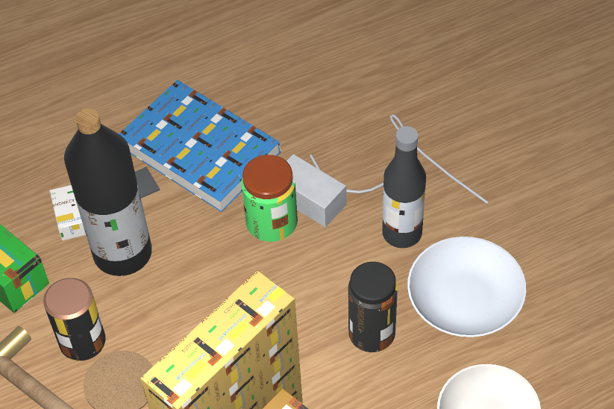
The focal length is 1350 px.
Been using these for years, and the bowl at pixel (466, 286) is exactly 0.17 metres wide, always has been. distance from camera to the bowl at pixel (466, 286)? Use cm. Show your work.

True size = 17.0 cm (given)
Edge pixels: (407, 286), (525, 286)
Size in the image = 525 - 407 = 118 px
Distance from the camera = focal length * true size / size in the image = 1350 * 17.0 / 118 = 194.5 cm
